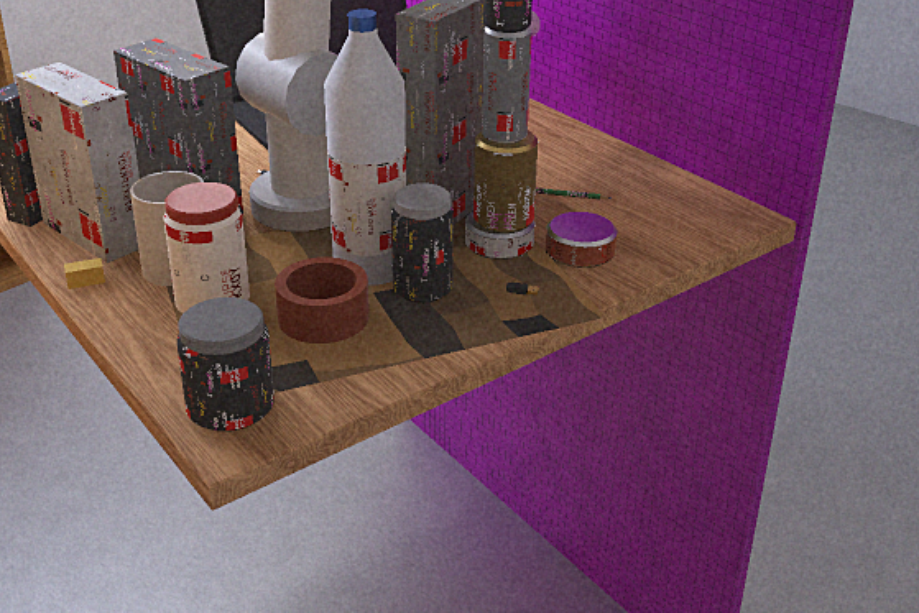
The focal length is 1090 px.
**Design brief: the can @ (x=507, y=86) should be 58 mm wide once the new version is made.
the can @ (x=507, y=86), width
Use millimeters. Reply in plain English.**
Width-wise, the can @ (x=507, y=86) comes in at 50 mm.

